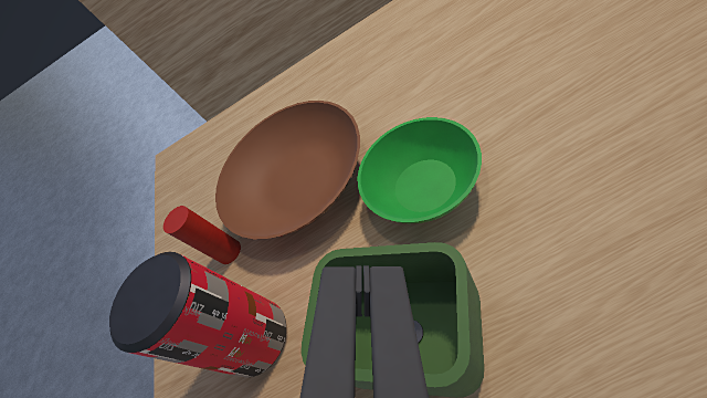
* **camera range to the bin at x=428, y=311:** 0.281 m
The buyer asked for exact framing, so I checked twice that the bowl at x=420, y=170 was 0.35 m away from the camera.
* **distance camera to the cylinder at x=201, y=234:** 0.352 m
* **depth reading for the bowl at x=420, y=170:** 0.35 m
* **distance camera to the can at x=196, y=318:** 0.236 m
